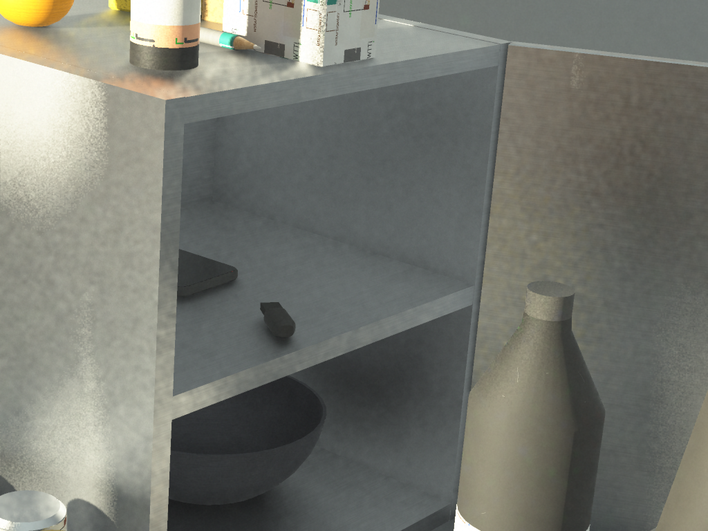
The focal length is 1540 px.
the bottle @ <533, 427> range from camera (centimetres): 95.2
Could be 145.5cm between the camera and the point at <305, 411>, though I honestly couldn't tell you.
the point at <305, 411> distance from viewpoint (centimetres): 135
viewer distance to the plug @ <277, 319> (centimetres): 111.2
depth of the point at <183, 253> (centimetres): 125.3
